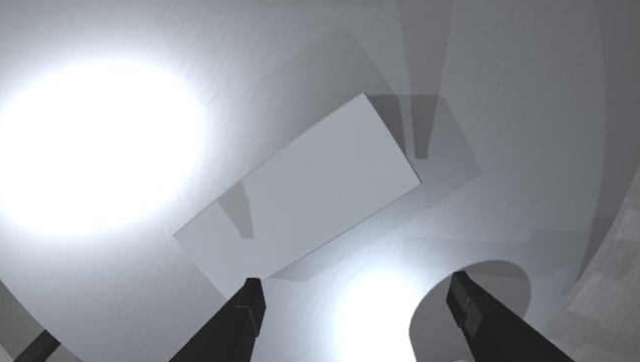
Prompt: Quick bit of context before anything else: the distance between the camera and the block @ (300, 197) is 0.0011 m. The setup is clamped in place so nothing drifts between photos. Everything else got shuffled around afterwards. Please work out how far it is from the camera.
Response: It looks closer to 0.132 m, so I'd double-check that 0.0011 m.

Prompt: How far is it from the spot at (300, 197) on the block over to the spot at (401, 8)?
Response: About 0.119 m.

